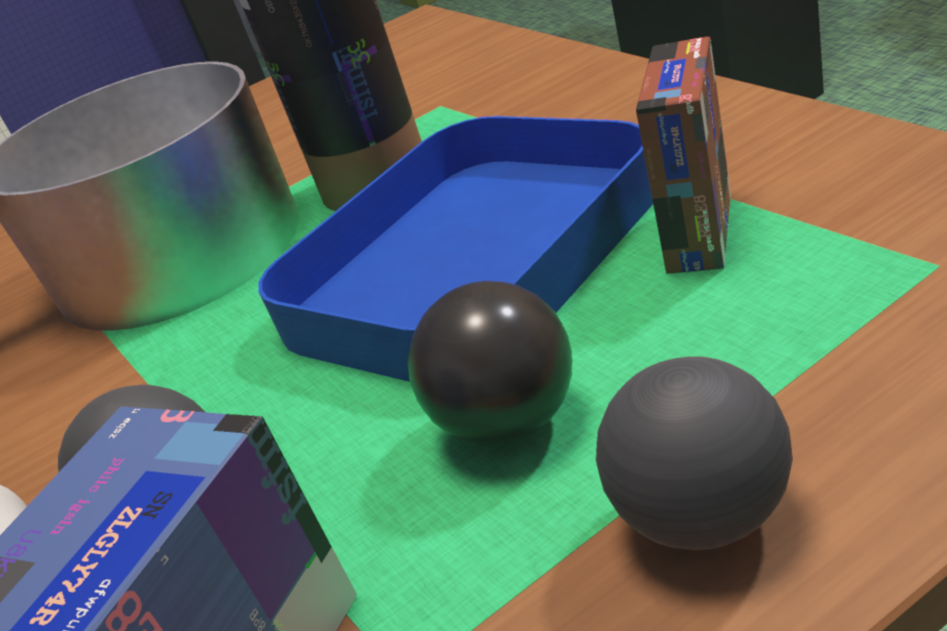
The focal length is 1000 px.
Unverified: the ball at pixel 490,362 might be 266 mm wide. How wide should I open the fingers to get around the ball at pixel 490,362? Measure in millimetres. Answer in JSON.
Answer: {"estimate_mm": 66}
